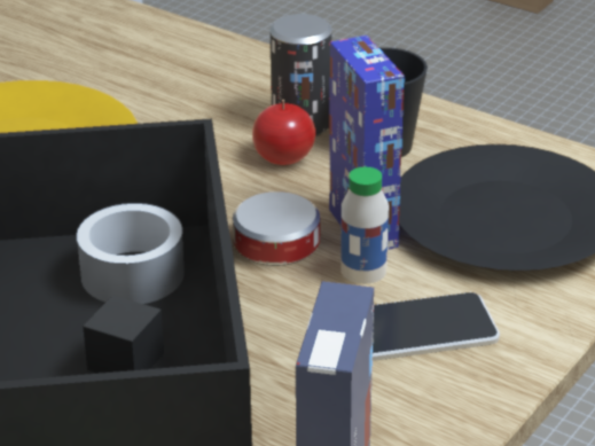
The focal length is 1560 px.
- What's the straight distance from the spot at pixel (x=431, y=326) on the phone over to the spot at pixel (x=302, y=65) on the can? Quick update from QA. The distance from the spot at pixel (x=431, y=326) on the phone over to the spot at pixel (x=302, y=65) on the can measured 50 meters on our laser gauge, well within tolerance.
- I think there's been a mix-up: it looks like 0.4 meters, not 50 meters.
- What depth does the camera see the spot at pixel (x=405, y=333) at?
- That's 1.4 meters.
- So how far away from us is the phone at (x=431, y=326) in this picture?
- Estimated at 1.4 meters.
